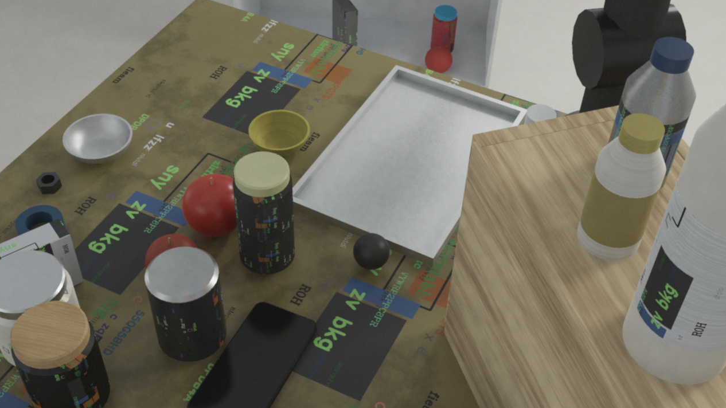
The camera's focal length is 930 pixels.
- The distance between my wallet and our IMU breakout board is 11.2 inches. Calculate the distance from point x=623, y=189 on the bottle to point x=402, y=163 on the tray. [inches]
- 21.8 inches.
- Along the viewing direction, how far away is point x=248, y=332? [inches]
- 39.8 inches.
